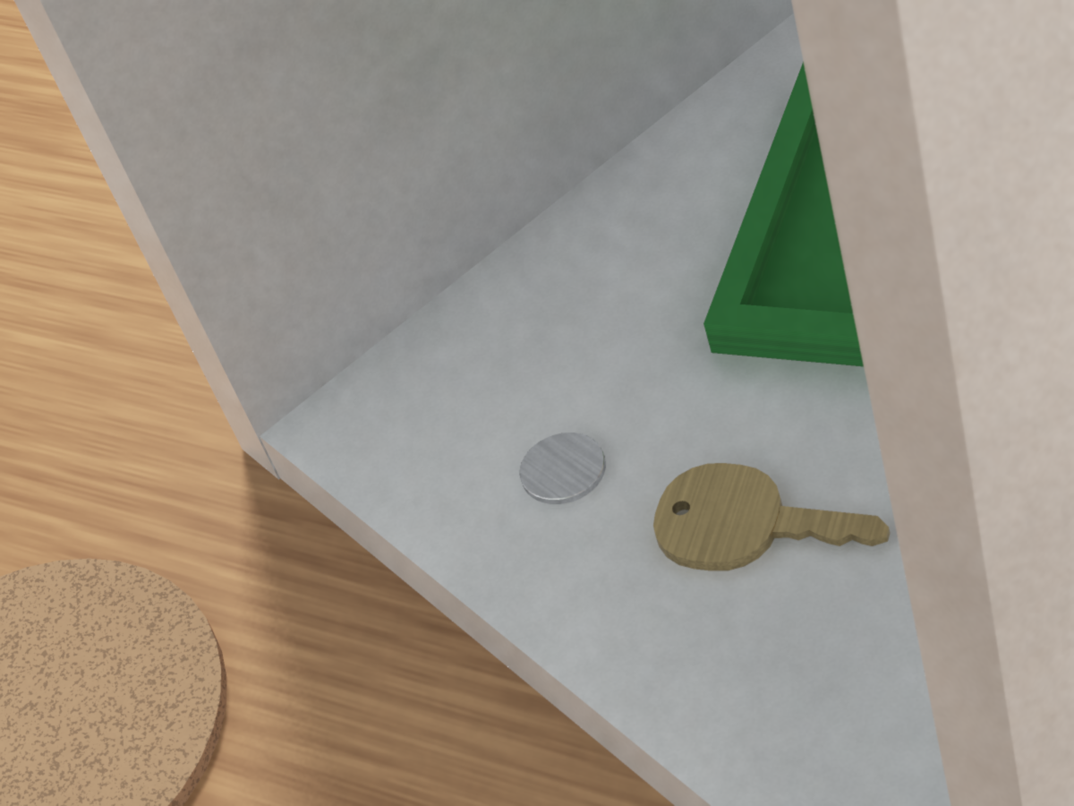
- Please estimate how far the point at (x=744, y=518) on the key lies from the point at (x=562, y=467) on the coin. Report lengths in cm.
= 4.7
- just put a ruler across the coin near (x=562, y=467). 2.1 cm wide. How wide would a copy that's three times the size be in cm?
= 6.3
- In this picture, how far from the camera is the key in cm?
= 53.7
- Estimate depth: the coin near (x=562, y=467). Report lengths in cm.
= 56.3
